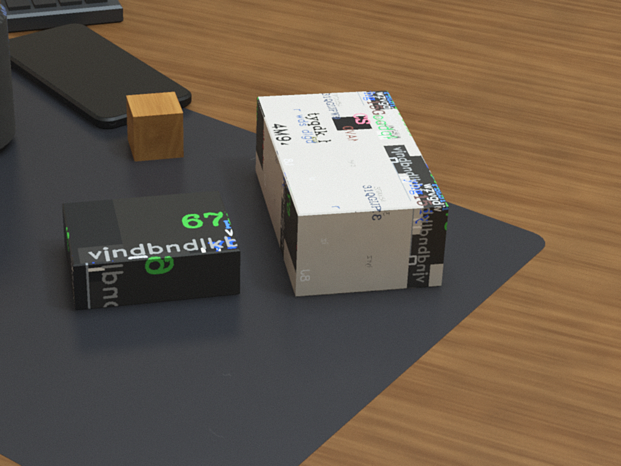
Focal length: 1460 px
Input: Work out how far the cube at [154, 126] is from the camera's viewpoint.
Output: Approx. 35.1 inches
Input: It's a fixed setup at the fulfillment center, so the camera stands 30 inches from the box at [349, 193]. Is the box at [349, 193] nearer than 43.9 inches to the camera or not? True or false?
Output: True
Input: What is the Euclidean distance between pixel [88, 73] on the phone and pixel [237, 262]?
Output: Approx. 11 inches
